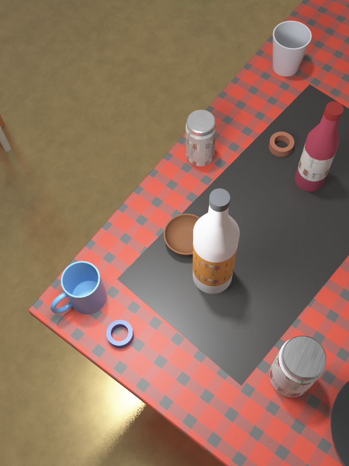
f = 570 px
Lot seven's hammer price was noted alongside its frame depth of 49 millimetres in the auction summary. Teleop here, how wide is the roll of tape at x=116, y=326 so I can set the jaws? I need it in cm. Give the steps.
Distance ≈ 103.0 cm
Endpoints: (107, 338), (132, 330)
Size in the image = √((132 - 107)² + (338 - 330)²) = 26 px
True size = distance × size in the image / focal length = 103.0 × 26 / 570 = 4.7 cm
